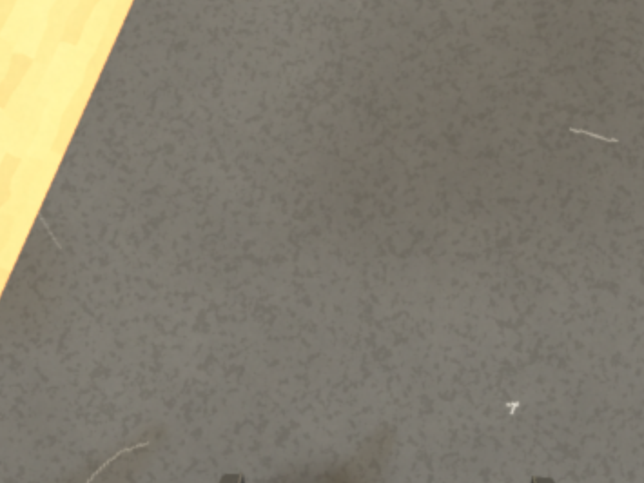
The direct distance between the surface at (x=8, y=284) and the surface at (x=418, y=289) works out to 5.2 inches.
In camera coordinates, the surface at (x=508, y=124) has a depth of 8.7 inches.
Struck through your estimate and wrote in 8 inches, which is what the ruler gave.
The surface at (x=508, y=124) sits 8 inches from the camera.
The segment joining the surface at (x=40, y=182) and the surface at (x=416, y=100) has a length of 32.5 inches.
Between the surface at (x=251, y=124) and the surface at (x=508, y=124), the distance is 3.1 inches.
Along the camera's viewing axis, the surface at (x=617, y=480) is 7.1 inches out.
